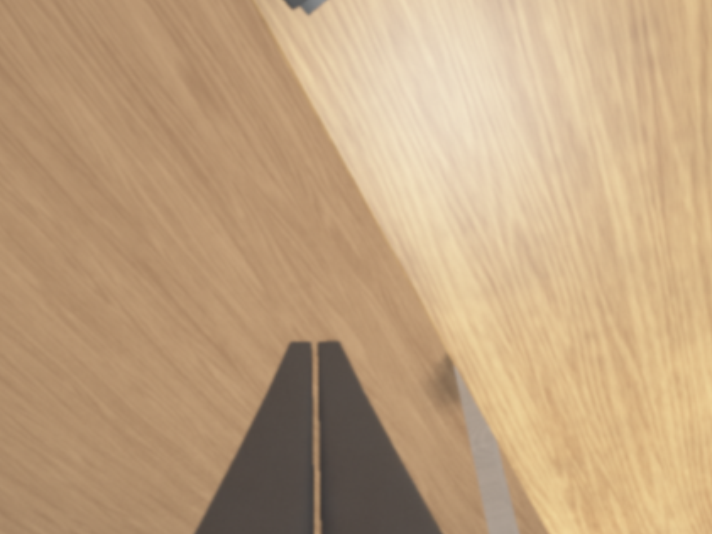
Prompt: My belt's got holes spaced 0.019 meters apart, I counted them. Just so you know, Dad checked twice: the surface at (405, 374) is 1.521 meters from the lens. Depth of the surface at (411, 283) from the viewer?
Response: 0.378 meters

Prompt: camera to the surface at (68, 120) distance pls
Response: 1.049 meters

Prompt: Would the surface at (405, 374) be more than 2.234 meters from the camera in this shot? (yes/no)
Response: no

